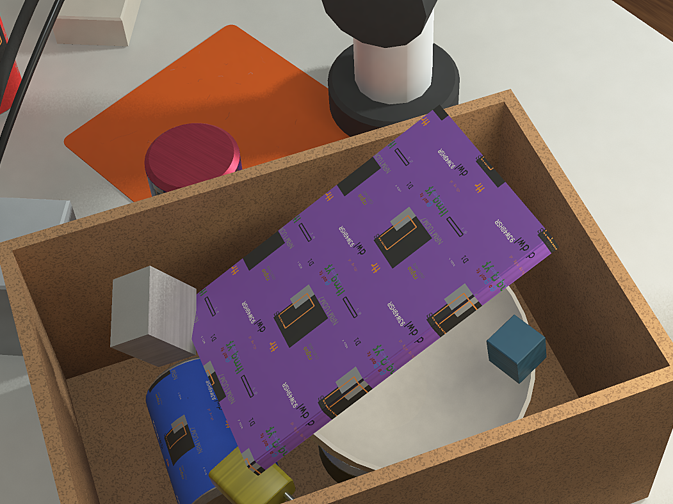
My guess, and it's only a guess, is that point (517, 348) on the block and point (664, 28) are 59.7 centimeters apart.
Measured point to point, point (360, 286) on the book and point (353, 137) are 15 centimeters apart.
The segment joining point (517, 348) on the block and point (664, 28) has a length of 160.6 centimeters.
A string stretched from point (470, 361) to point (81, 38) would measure 53.1 centimeters.
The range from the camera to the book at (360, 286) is 77 centimeters.
